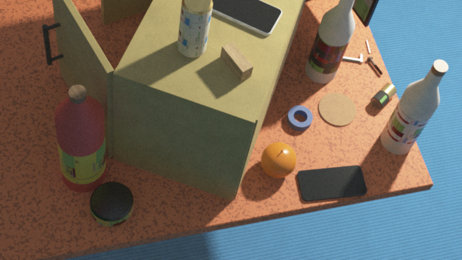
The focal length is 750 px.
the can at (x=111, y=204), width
About 0.08 m
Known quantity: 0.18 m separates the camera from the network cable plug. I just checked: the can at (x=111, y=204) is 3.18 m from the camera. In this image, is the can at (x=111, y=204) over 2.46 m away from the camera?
Yes
